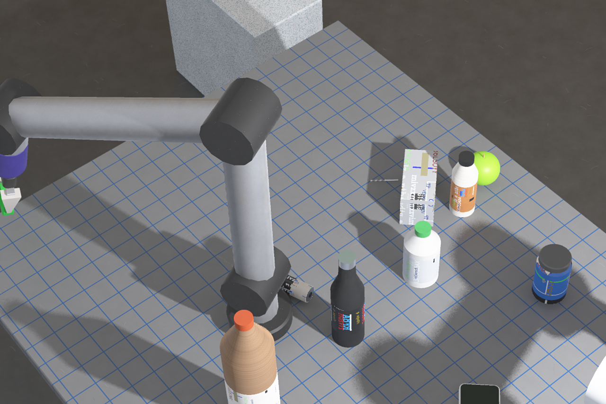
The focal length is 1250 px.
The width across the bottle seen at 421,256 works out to 0.07 m.
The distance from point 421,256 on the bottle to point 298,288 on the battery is 0.24 m.
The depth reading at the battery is 2.32 m.
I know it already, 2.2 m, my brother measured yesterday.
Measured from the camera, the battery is 2.2 m away.
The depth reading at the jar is 2.13 m.
